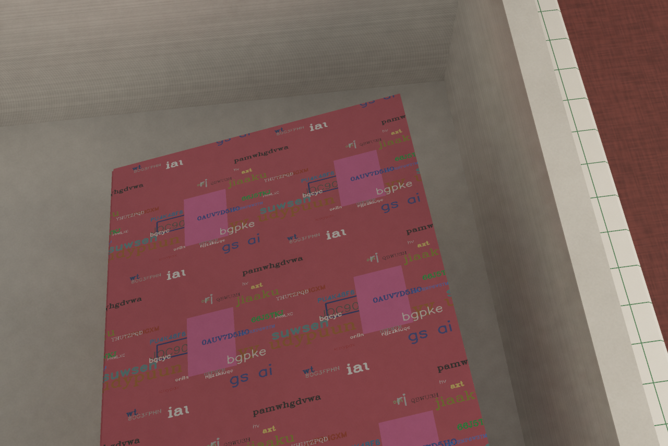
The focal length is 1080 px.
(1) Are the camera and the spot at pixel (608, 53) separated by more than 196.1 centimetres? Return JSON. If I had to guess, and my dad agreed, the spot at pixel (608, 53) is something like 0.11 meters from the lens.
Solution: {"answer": false}
